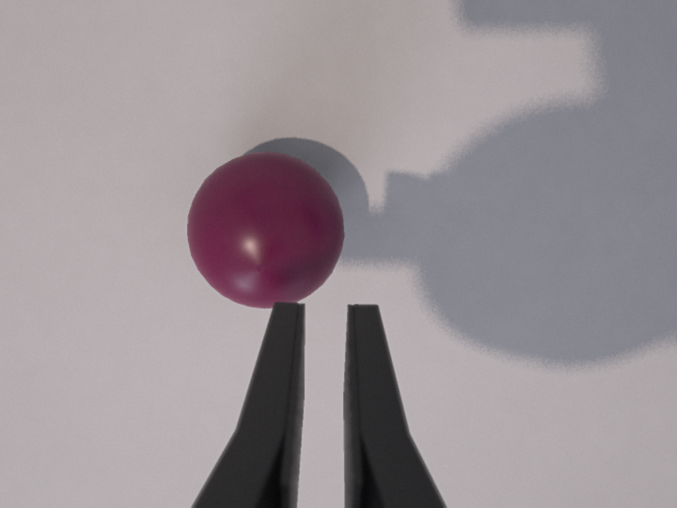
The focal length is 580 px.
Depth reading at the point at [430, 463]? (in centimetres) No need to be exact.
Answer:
Approx. 22 cm
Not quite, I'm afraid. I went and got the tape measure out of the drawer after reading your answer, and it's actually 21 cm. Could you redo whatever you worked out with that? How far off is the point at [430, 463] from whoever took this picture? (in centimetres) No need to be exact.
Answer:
21 cm
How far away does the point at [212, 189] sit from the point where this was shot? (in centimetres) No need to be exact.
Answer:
Approx. 13 cm
